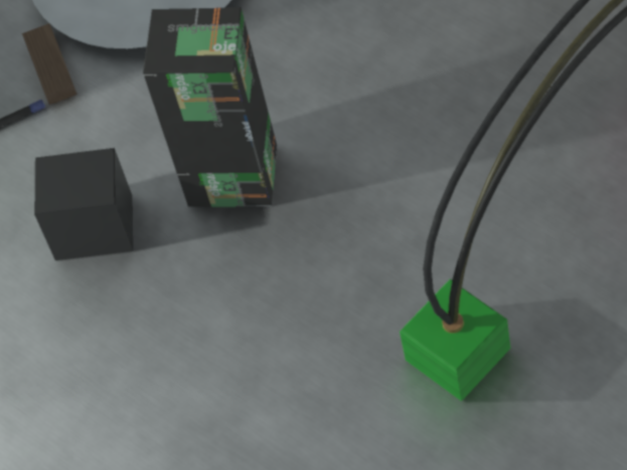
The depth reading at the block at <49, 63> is 1.97 m.
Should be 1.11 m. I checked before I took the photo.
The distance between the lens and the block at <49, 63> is 1.11 m.
